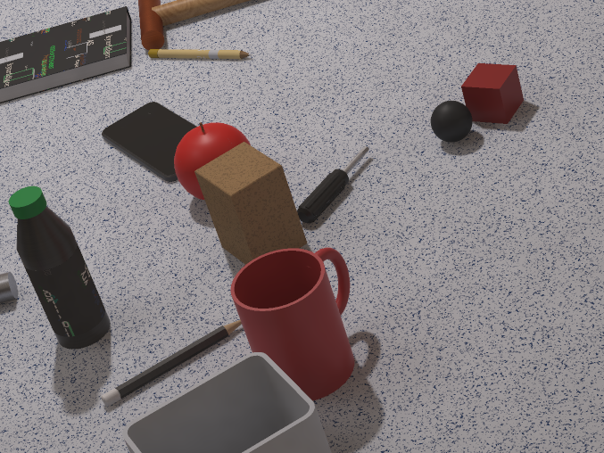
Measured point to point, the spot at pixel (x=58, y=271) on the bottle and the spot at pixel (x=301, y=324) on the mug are 25 cm apart.
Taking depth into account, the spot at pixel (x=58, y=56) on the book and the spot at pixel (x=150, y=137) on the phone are 24 cm apart.
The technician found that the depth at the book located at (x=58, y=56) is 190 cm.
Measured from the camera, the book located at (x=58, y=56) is 190 cm away.
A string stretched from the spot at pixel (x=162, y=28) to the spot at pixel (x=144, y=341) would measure 55 cm.
